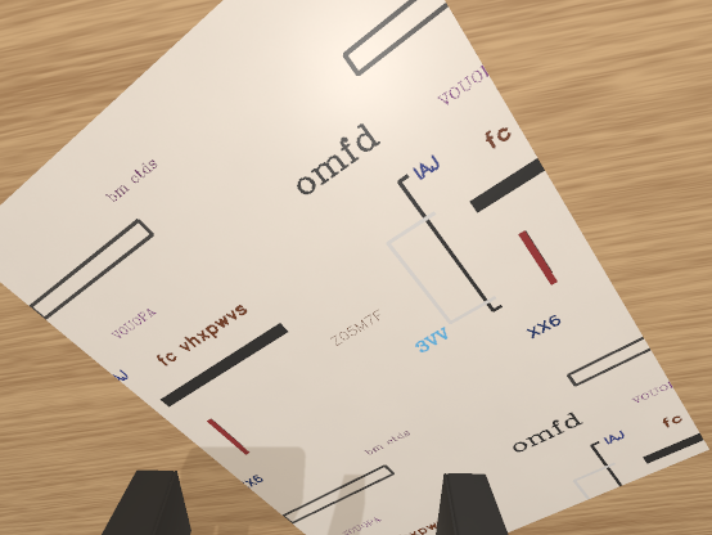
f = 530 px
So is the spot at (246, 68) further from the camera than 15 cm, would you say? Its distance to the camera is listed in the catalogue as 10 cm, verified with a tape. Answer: nope
